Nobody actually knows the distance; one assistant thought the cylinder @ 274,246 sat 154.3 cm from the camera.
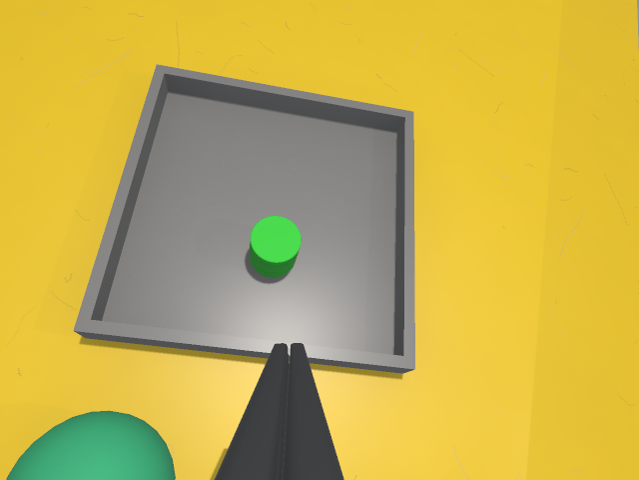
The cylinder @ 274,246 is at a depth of 24.8 cm.
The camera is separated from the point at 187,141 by 29.7 cm.
